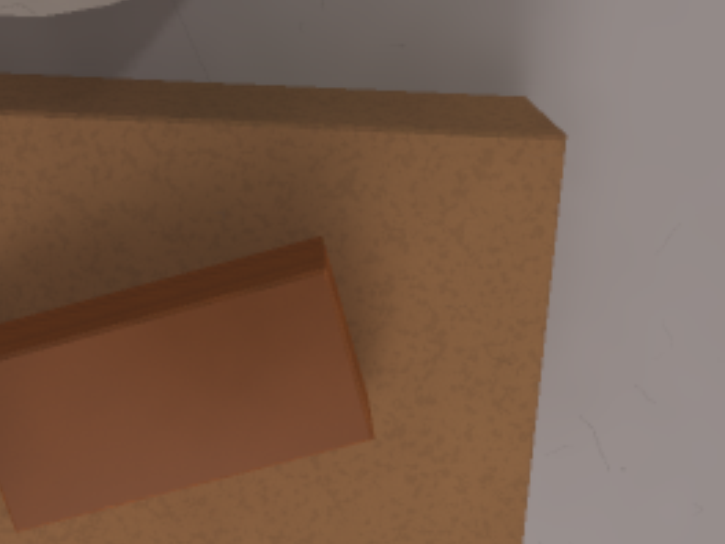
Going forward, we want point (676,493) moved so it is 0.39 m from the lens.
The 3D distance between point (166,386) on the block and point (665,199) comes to 0.115 m.
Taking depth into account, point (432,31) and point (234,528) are 0.103 m apart.
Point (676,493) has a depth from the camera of 0.286 m.
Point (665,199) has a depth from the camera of 0.265 m.
